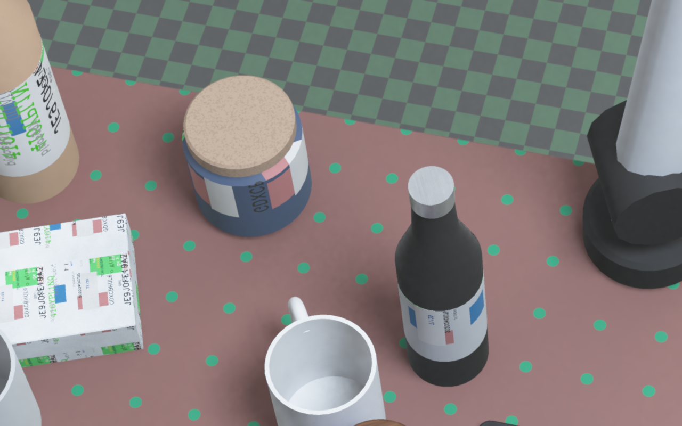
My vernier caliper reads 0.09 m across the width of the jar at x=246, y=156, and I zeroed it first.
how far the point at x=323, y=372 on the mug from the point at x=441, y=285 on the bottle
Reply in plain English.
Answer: Between the point at x=323, y=372 on the mug and the point at x=441, y=285 on the bottle, the distance is 0.17 m.
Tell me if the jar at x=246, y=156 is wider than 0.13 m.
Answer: nope
